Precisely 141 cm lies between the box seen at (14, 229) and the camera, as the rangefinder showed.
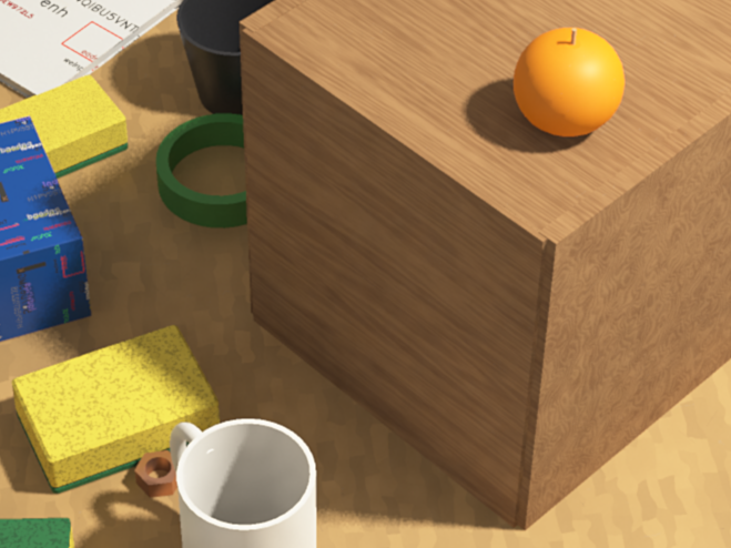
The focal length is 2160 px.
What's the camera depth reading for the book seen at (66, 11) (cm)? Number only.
166
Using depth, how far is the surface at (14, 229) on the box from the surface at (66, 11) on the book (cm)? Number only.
31
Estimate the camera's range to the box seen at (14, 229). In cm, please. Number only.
141
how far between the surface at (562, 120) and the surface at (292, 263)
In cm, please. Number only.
26
